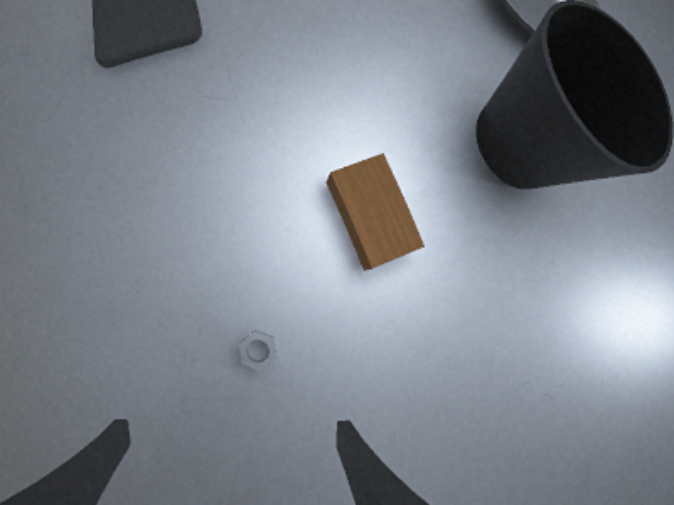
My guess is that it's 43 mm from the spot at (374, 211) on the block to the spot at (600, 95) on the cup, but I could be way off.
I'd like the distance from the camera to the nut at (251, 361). approximately 214 mm
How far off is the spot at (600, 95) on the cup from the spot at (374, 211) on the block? approximately 164 mm
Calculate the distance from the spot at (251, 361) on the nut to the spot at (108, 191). approximately 133 mm
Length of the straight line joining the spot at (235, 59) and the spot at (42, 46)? approximately 147 mm
